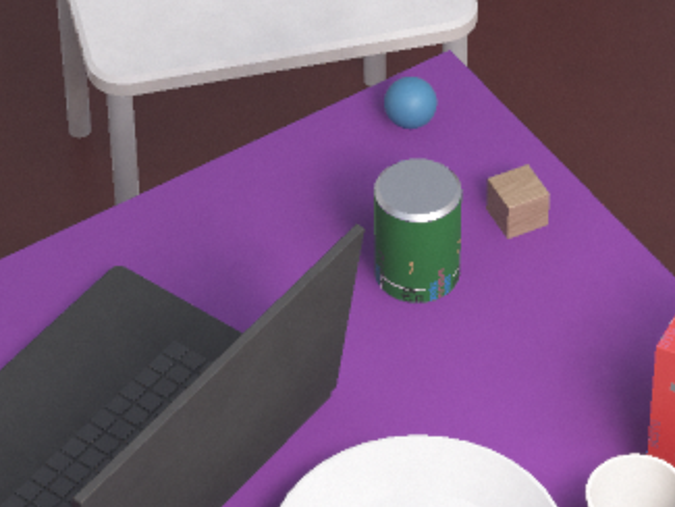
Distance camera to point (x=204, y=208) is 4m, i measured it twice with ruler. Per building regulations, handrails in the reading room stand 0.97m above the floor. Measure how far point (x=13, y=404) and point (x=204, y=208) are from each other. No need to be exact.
0.4m
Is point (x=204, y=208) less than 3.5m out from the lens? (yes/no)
No
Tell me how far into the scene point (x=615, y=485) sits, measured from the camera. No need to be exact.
3.6m
